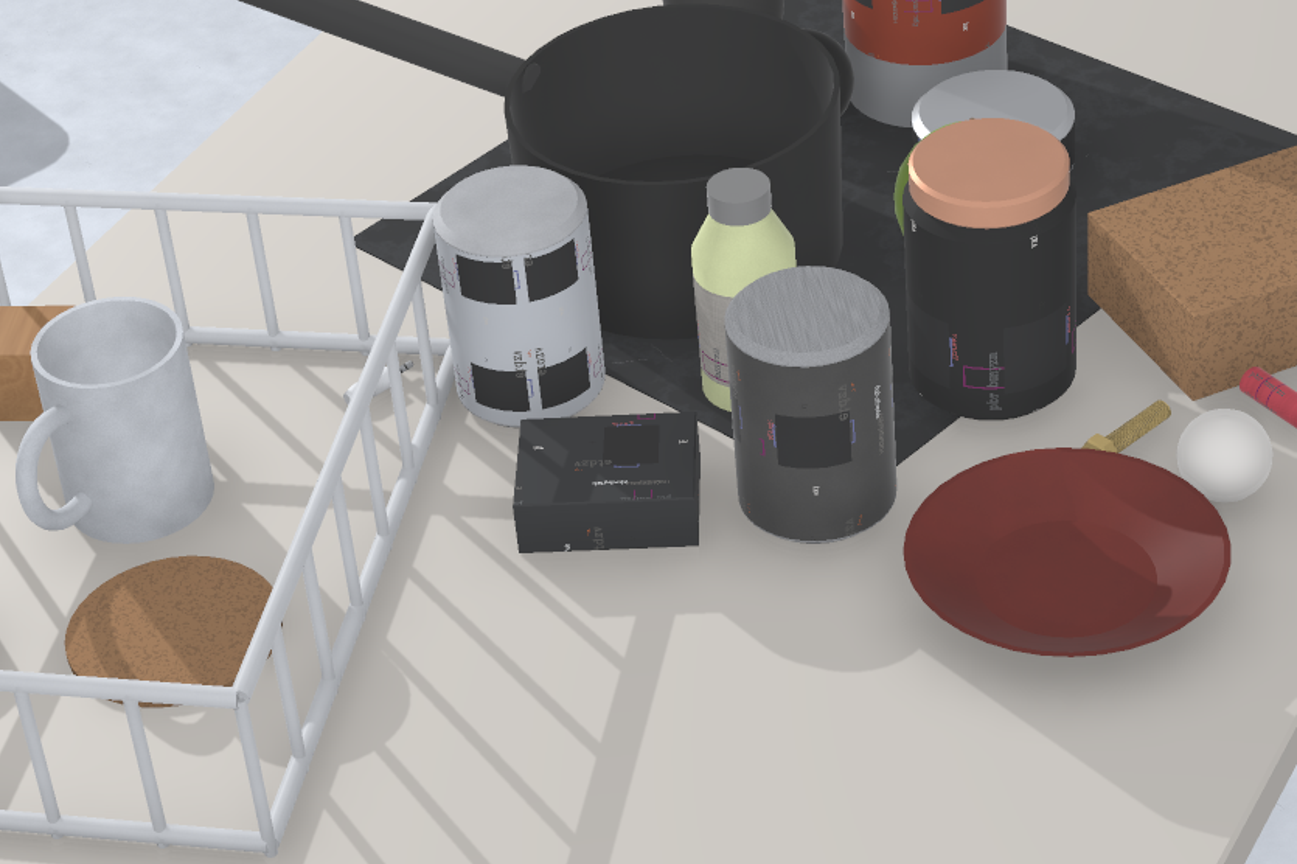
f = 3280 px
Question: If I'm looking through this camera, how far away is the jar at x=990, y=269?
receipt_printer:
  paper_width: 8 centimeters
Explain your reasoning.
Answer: Actual size ~ 14.3 cm
Opposite edges: (989, 118), (989, 420)
Apparent size = 420 - 118 = 302 px
Depth = focal length * actual size / apparent size = 3280 * 14.3 / 302 = 155.3 cm
